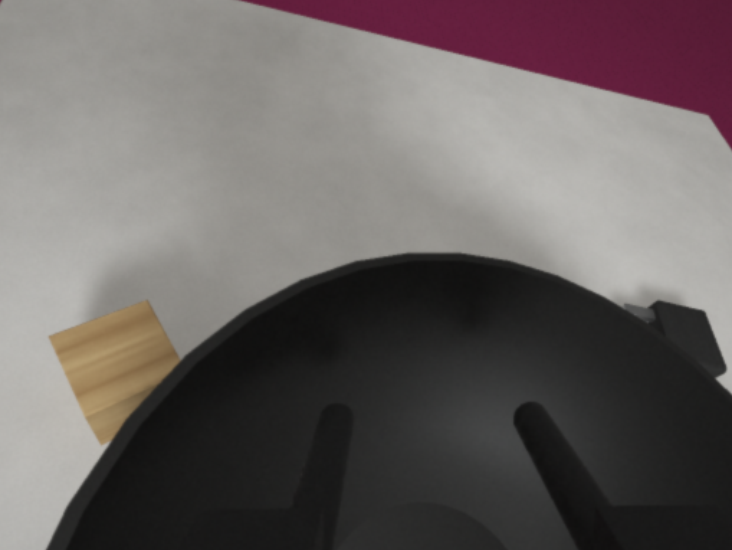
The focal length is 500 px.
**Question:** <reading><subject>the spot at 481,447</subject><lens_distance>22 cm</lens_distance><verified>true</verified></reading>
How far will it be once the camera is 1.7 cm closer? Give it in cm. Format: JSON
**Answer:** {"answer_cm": 20.3}

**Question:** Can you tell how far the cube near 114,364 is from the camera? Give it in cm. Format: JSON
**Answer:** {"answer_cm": 18.4}

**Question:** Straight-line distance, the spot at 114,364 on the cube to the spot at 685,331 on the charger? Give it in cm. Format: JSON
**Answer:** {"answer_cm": 31}

